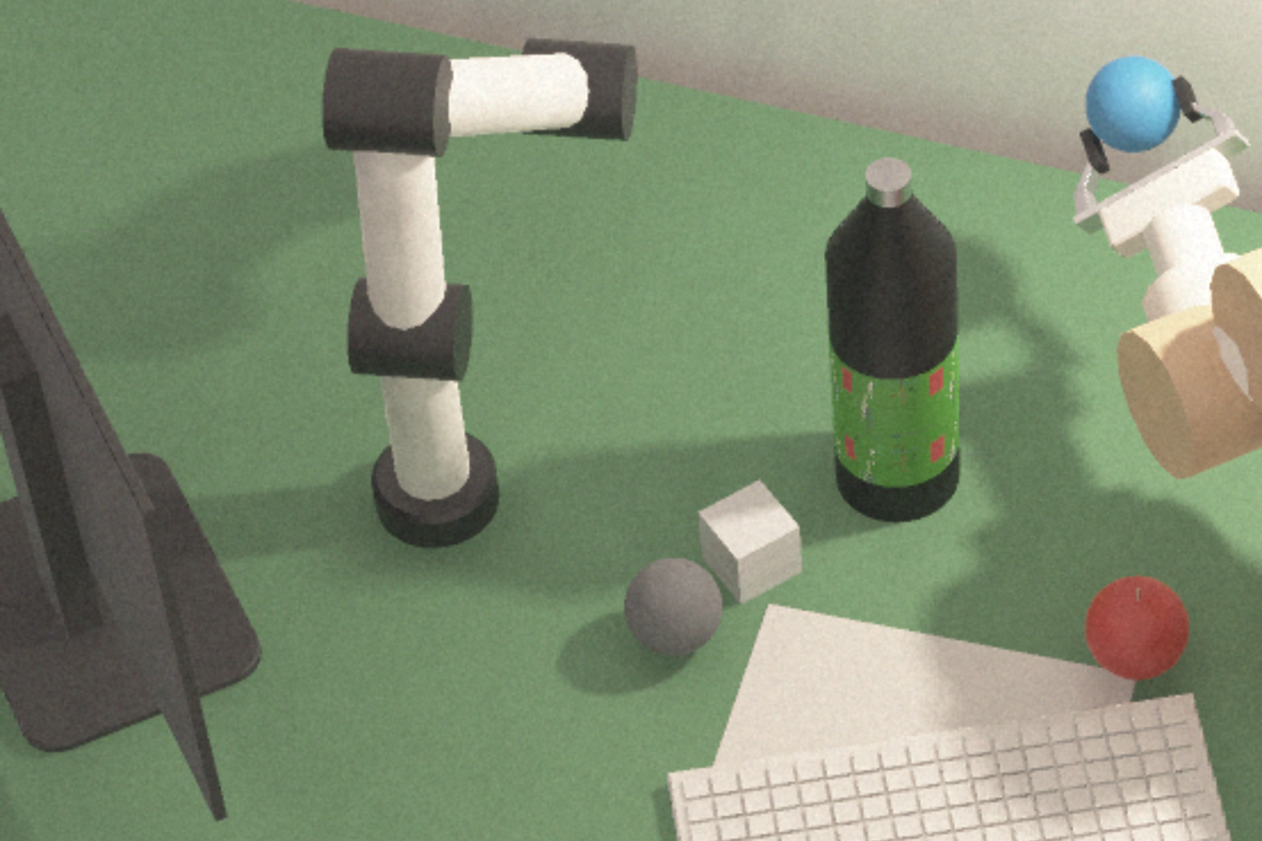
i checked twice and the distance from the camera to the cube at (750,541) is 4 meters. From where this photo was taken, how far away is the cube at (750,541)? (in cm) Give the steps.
Distance from the camera ≈ 400.0 cm (as stated)
There's nothing to calculate: the depth is 400.0 cm.
